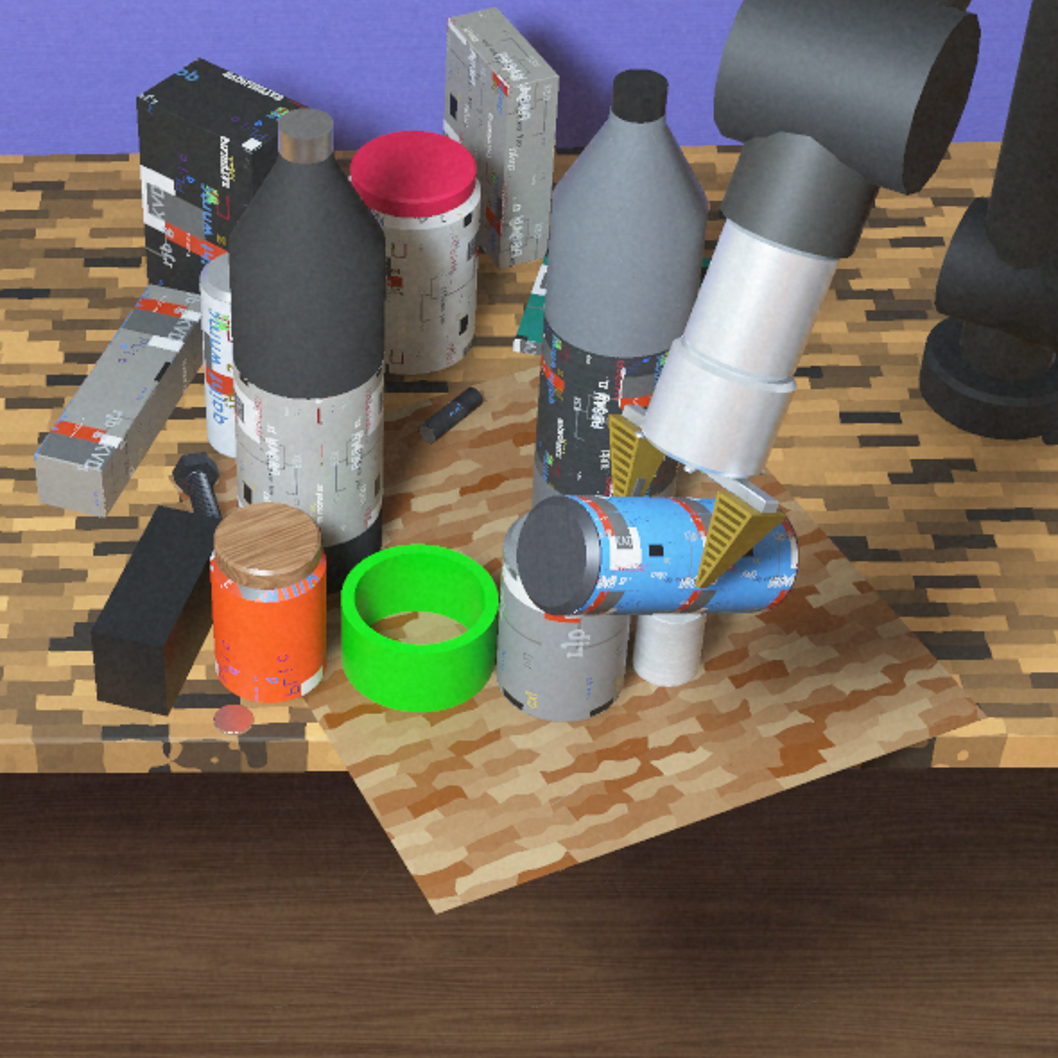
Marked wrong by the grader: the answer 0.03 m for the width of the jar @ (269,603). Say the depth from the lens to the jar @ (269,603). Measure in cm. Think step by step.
True span ≈ 6.4 cm
Edges: (212, 602), (325, 602)
Span in pixels = 325 − 212 = 113 px
Focal length ≈ 2550 px
Depth = focal length × true span / span in pixels = 2550 × 6.4 / 113 = 144.4 cm
